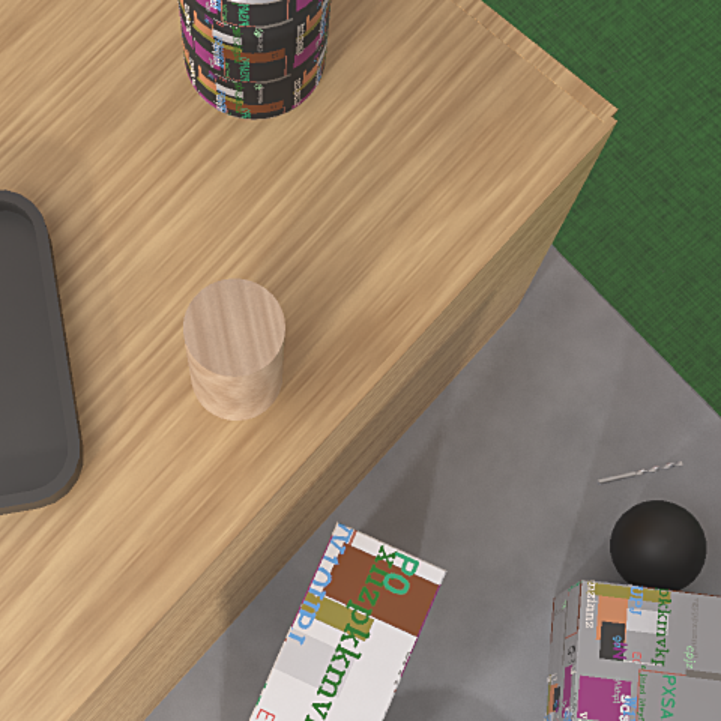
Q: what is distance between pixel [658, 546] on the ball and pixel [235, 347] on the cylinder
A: Around 409mm
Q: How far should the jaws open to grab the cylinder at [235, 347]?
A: Around 38mm
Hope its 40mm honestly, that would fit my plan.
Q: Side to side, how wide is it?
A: Around 38mm
